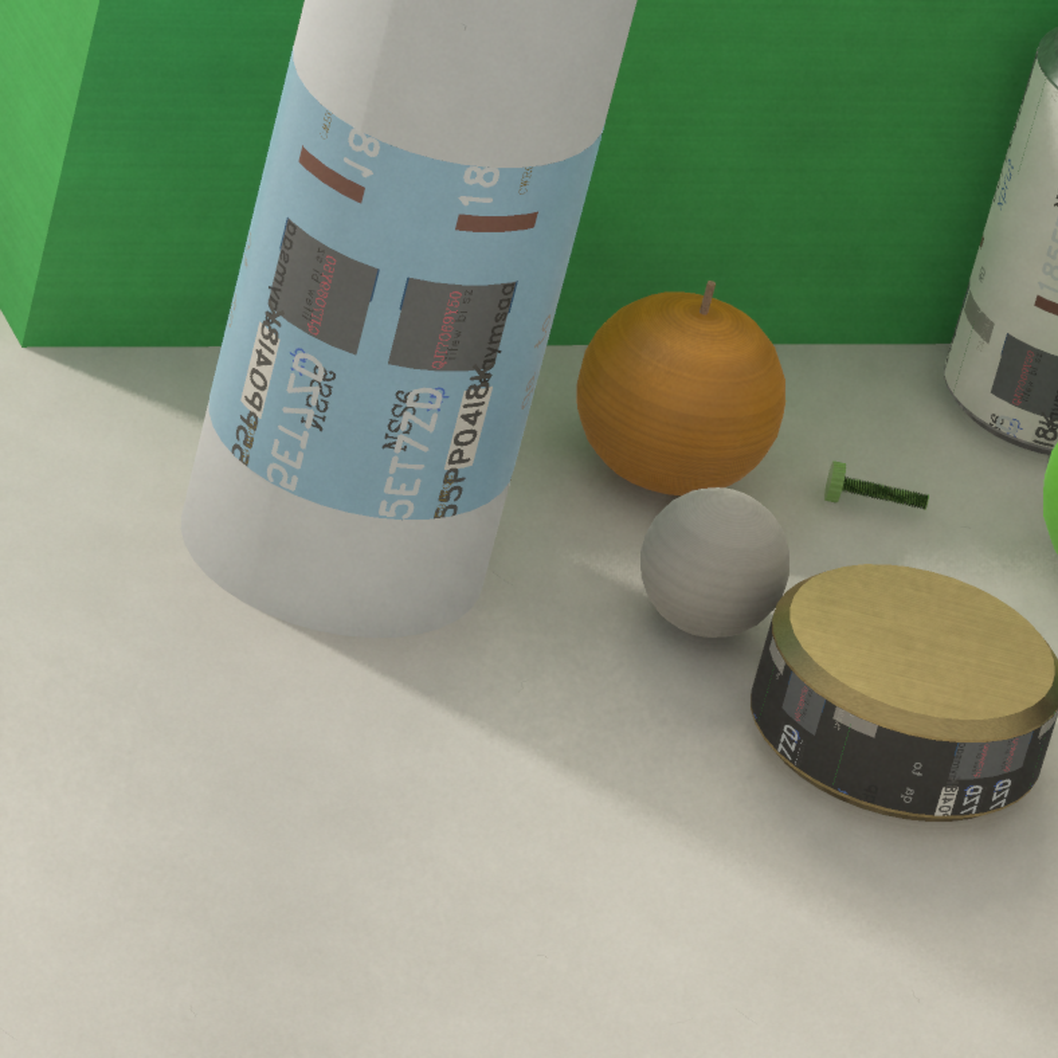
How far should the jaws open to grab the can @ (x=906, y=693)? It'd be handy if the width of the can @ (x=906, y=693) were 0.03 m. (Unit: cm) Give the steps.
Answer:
Distance from the camera ≈ 226.0 cm
Edges: (762, 649), (1050, 736)
Apparent size = √((1050 - 762)² + (736 - 649)²) = 301 px
Focal length ≈ 8080 px
Real size = distance from the camera · apparent size / focal length = 226.0 · 301 / 8080 = 8.4 cm
